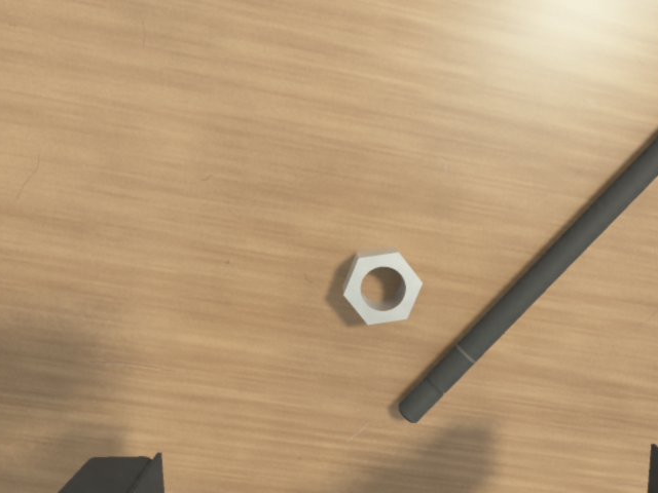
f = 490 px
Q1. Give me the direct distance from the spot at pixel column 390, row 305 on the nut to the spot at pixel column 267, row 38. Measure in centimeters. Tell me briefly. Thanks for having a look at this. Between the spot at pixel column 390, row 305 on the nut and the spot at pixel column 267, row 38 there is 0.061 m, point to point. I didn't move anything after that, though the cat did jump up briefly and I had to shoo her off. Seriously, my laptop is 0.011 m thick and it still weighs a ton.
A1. It comes to 6.1 centimetres.

